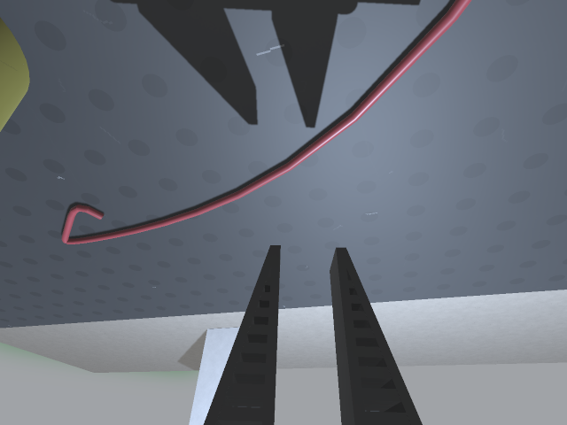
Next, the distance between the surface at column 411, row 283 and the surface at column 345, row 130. 6.6 in
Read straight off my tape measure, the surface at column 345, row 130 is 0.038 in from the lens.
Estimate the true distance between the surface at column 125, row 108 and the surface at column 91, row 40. 1.1 in
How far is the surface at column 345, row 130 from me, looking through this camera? It looks closer to 5.6 in, so I'd double-check that 0.038 in.
